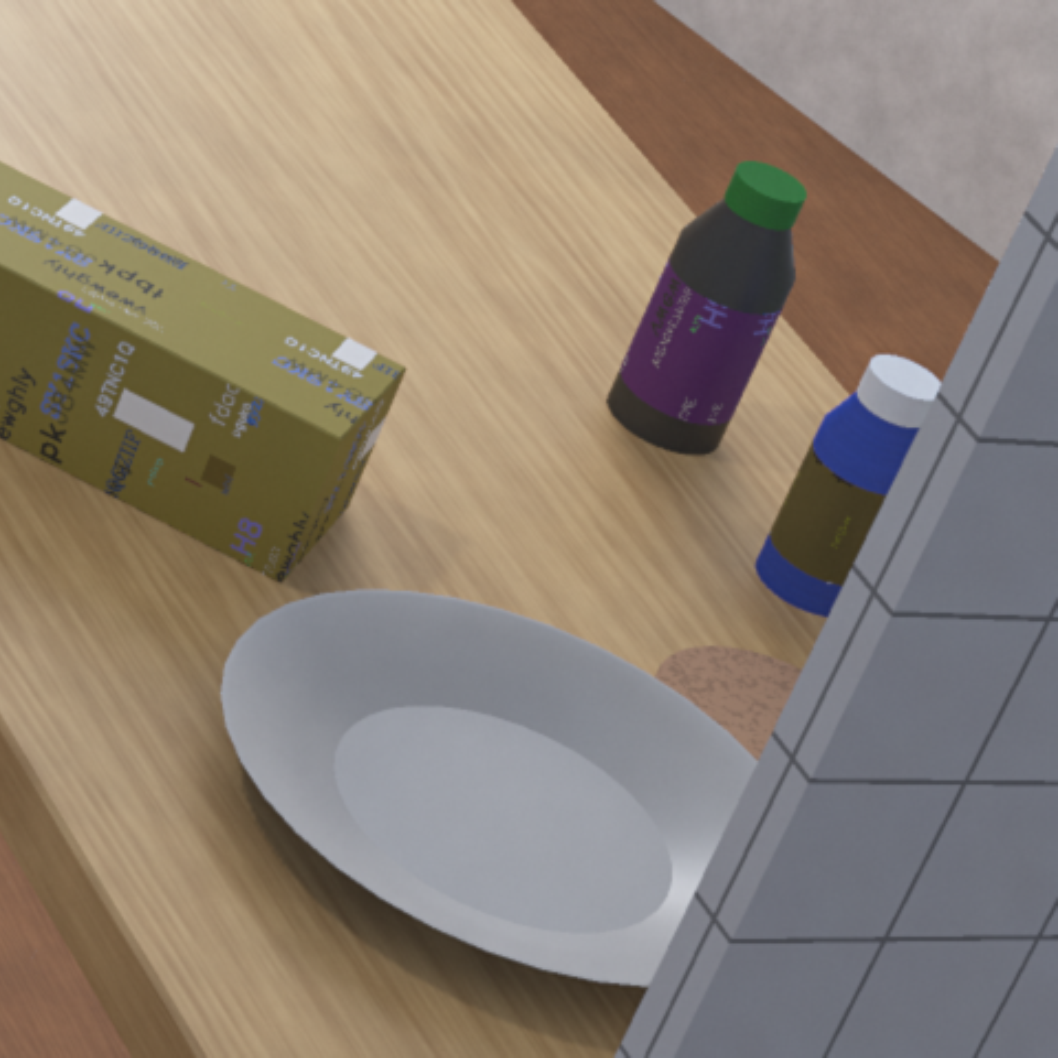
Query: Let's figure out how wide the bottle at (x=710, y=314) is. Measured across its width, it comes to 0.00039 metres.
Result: 0.00039 metres can't be right. It looks like about 0.05 metres.
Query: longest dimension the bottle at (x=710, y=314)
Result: 0.12 metres
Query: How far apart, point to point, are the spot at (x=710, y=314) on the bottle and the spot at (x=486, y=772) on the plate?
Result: 0.3 metres
